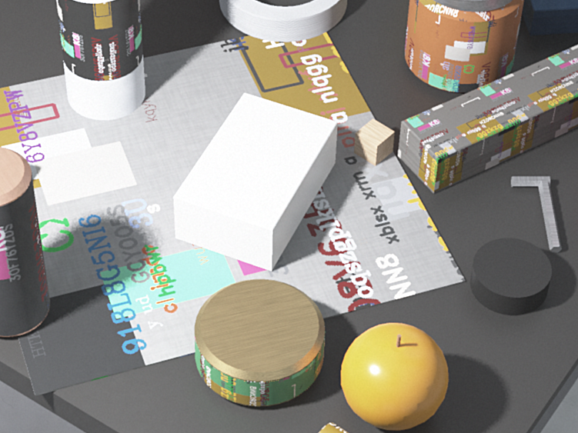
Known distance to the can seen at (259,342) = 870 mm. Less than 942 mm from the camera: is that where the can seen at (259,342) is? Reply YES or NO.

YES

